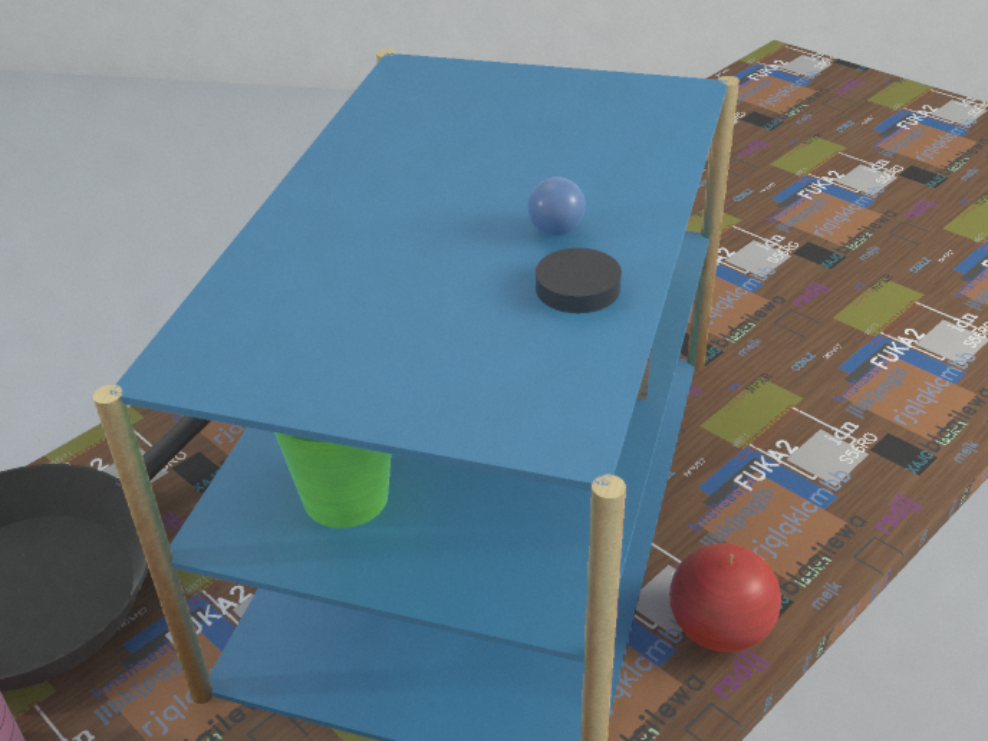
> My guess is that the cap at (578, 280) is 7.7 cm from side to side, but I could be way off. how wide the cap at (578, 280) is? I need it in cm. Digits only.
5.4
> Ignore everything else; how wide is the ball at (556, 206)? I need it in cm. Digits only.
3.8
